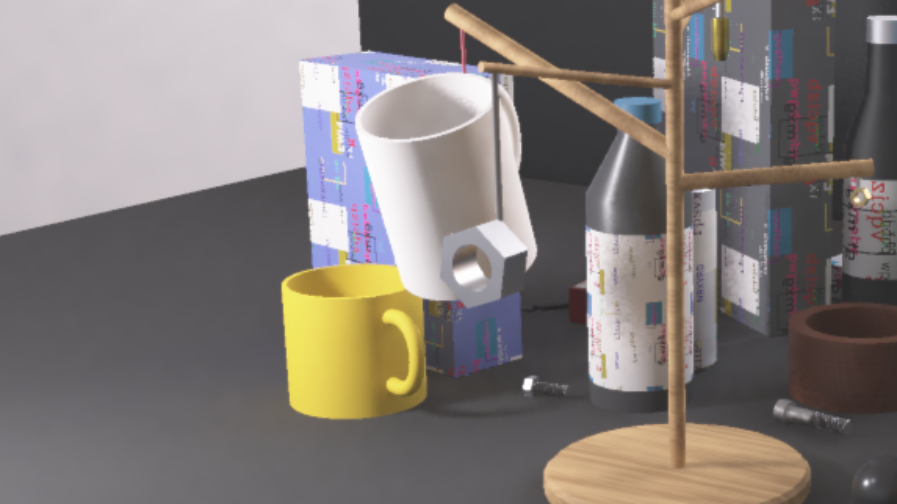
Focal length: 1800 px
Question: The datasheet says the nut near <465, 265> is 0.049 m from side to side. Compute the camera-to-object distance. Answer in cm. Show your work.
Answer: Real span: about 4.9 cm (as stated)
Endpoints: (440, 278), (526, 249)
Span in pixels = sqrt((526 - 440)^2 + (278 - 249)^2) = 91 px
Depth = focal length * real span / span in pixels = 1800 * 4.9 / 91 = 96.9 cm
